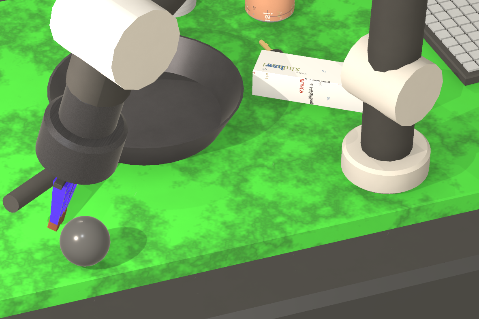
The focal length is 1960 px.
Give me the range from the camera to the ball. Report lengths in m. 2.16 metres
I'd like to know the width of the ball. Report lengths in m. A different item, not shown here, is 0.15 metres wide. 0.06 metres
